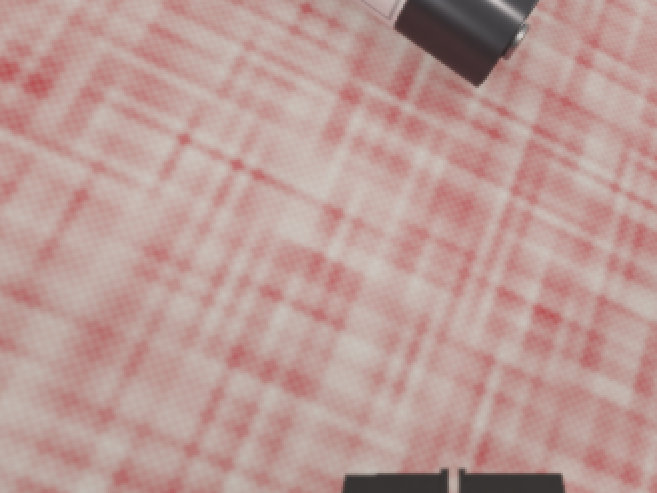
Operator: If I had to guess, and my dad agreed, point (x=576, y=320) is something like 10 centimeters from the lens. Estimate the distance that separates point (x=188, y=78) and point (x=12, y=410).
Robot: 5 centimeters
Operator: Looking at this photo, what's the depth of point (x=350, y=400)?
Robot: 12 centimeters
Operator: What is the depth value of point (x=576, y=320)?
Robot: 14 centimeters
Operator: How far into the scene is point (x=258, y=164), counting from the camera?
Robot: 14 centimeters
